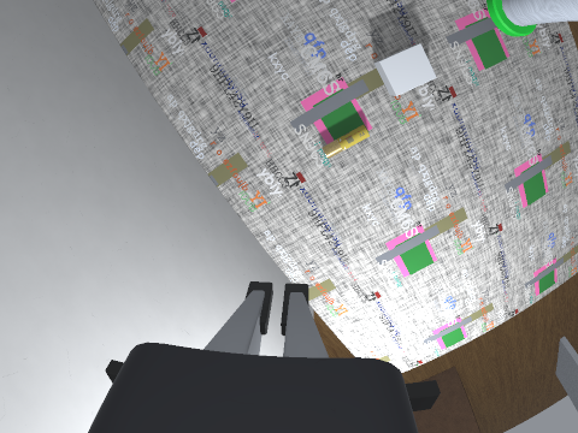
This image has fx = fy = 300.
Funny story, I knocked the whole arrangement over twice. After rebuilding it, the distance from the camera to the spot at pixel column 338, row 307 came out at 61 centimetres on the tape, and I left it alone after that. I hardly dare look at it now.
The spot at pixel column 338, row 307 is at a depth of 61 centimetres.
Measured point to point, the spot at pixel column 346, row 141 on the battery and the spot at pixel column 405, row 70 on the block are 14.3 centimetres apart.
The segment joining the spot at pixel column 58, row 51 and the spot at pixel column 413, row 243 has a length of 96.9 centimetres.
